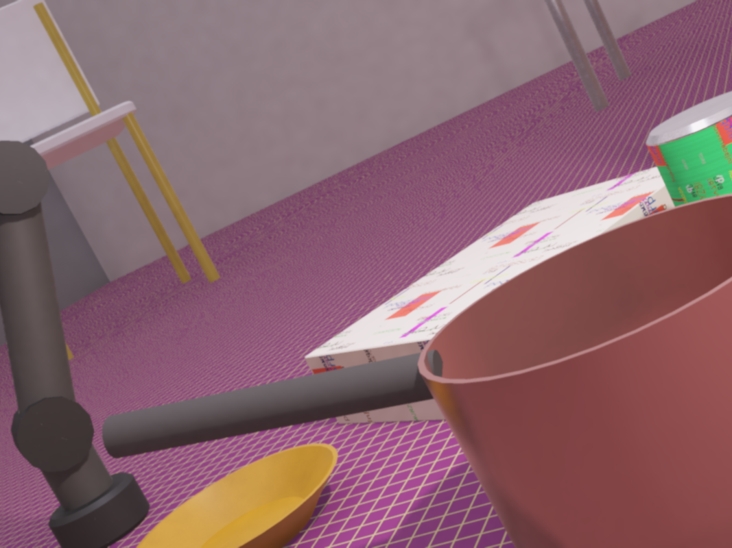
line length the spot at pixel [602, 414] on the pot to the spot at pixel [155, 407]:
0.23 meters.
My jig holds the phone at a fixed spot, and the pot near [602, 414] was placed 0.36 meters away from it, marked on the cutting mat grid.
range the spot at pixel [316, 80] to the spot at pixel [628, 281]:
3.87 meters.
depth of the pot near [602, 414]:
0.36 meters.
